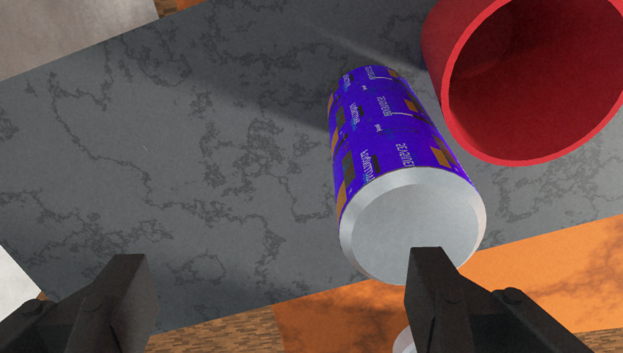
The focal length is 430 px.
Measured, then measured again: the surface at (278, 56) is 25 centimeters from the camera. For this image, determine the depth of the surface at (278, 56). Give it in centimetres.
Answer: 25 cm.
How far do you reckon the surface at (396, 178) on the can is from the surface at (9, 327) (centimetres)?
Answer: Roughly 11.1 cm.
